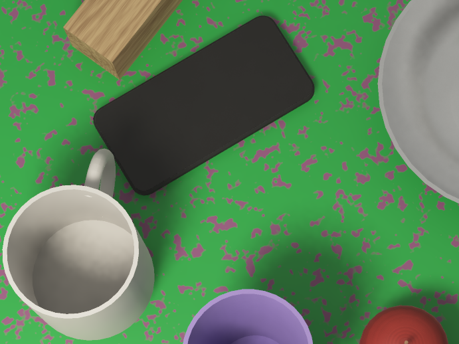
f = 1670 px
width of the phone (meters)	0.074
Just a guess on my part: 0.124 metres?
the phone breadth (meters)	0.074
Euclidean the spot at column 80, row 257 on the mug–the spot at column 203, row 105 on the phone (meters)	0.141
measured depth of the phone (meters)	1.206
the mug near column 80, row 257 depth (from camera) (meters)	1.188
